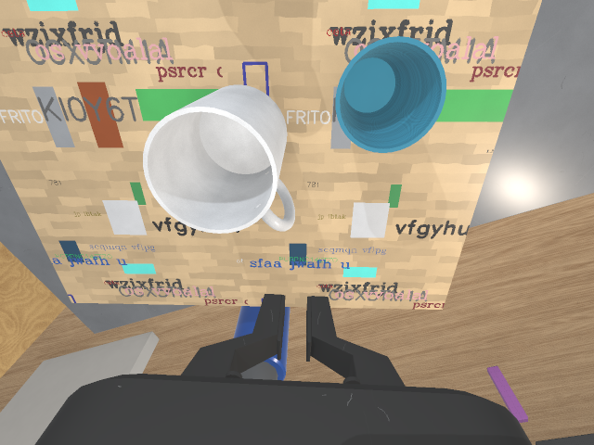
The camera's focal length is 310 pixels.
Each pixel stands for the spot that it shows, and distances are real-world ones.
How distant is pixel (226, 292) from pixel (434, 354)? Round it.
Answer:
155 cm.
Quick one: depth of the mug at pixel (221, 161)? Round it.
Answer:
31 cm.
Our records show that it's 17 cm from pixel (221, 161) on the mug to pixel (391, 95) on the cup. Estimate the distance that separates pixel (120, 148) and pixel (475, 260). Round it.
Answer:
134 cm.
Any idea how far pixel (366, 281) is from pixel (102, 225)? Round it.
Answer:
32 cm.
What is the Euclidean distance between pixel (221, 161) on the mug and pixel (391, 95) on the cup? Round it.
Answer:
17 cm.
